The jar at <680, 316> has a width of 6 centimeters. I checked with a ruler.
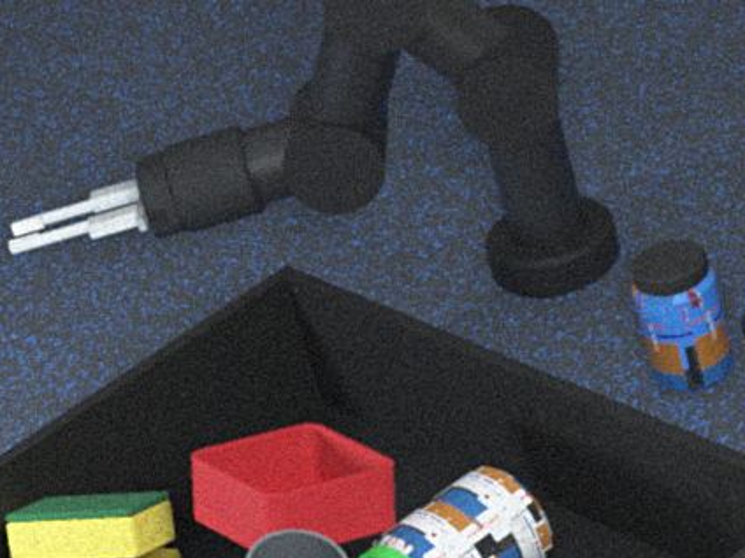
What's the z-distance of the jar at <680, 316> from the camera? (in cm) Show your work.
Real size ≈ 6.0 cm (given)
Edges: (642, 325), (720, 307)
Apparent size = √((720 − 642)² + (325 − 307)²) = 80 px
Focal length ≈ 4370 px
Distance from the camera = focal length × real size / apparent size = 4370 × 6.0 / 80 = 327.8 cm
